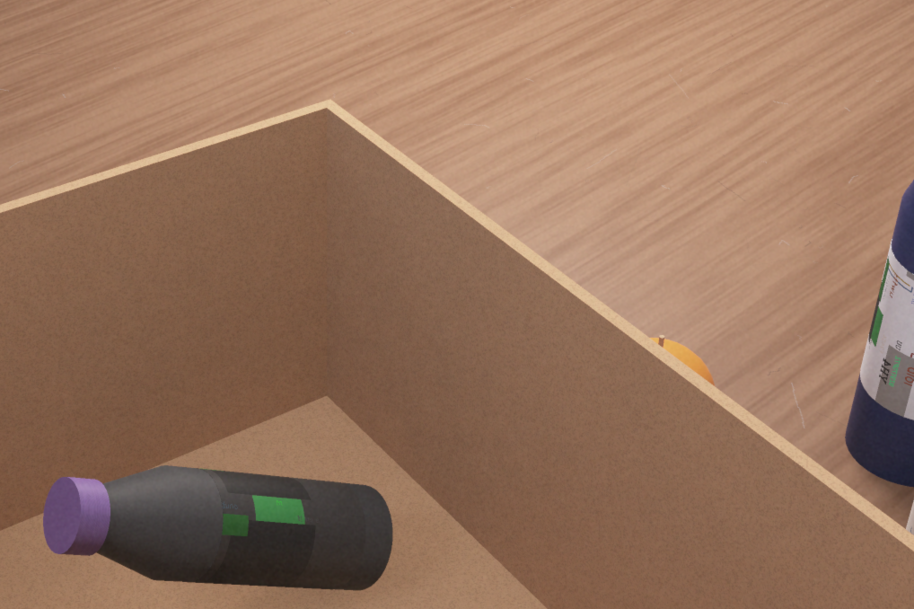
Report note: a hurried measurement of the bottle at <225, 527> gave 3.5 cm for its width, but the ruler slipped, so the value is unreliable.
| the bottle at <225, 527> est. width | 4.6 cm |
